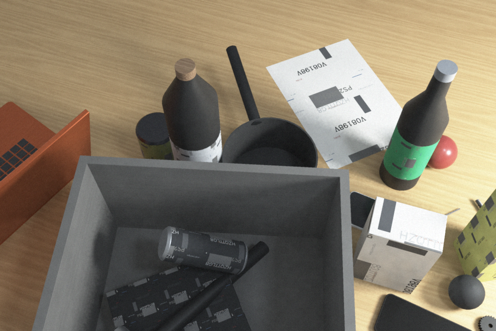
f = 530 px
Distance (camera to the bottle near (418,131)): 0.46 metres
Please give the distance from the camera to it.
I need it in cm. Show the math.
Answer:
Distance ≈ 46.0 cm (as stated)
No estimate is needed, so the answer is 46.0 cm.
